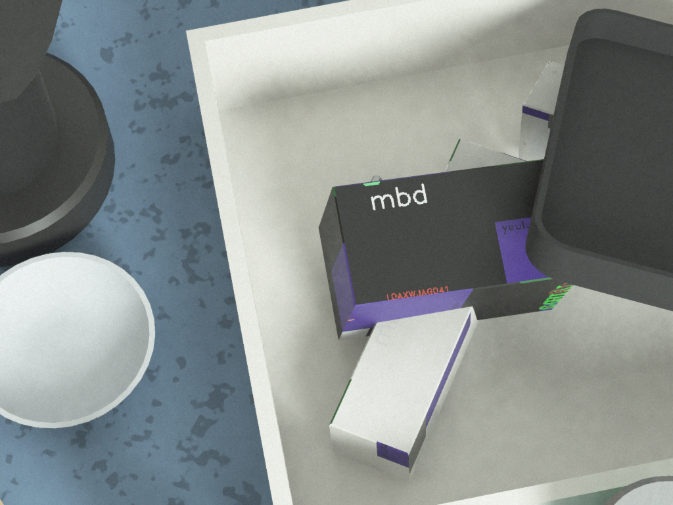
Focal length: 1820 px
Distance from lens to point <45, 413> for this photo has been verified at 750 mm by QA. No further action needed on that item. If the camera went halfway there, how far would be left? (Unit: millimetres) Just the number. 375
